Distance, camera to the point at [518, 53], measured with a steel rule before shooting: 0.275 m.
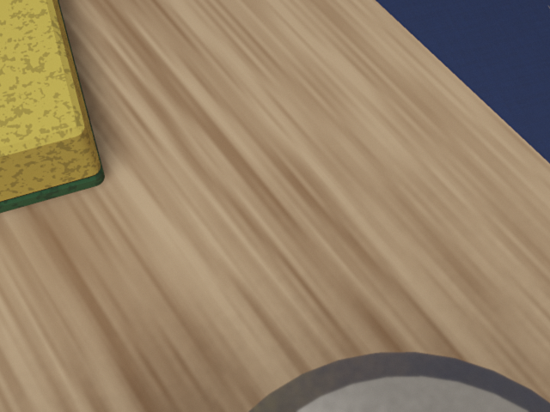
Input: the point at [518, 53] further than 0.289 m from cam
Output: no
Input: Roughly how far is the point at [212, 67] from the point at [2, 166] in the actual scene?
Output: ~0.091 m
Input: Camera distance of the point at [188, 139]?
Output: ~0.254 m
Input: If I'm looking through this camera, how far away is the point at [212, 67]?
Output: ~0.27 m
